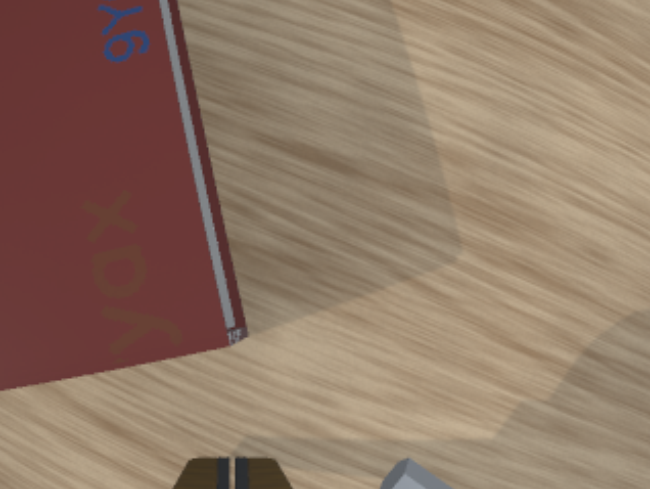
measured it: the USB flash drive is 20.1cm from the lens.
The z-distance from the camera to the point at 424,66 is 12.1cm.
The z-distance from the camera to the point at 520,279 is 11.7cm.
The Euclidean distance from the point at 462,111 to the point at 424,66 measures 1.2cm.
